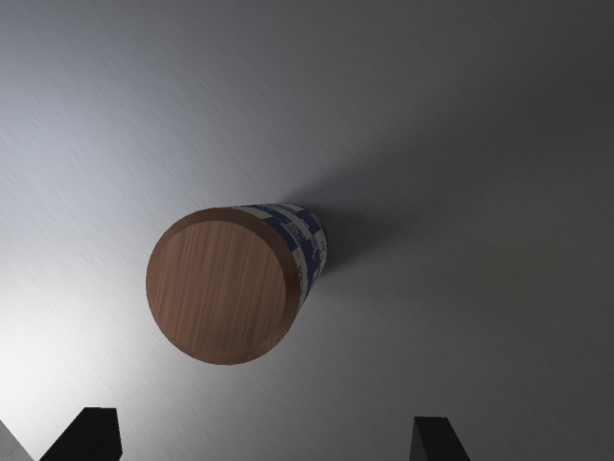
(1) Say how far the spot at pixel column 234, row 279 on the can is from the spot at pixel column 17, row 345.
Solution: Approx. 24.7 centimeters
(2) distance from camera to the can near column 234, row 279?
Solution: Approx. 14.3 centimeters
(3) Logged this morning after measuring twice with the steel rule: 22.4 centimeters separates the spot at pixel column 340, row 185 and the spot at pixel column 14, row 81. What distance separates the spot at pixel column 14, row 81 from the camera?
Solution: Approx. 29.1 centimeters
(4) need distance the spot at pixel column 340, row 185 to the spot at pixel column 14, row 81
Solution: 22.4 centimeters
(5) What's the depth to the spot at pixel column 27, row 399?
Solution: Approx. 30.7 centimeters
